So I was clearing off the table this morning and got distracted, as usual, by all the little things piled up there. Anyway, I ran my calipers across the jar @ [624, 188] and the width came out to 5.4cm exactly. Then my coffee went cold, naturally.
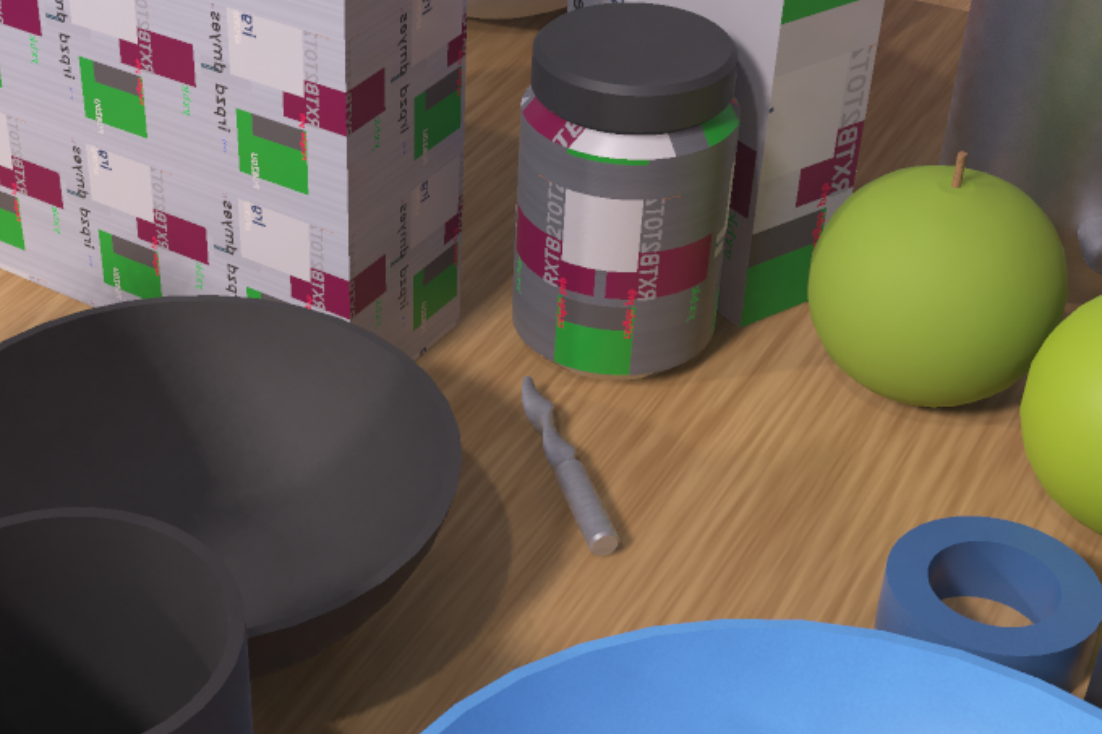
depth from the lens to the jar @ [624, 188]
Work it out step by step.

Physical size = 5.4 cm (as stated)
Edges: (517, 186), (729, 195)
Apparent size = √((729 - 517)² + (195 - 186)²) = 212 px
Focal length ≈ 1880 px
Depth = focal length × physical size / apparent size = 1880 × 5.4 / 212 = 47.9 cm
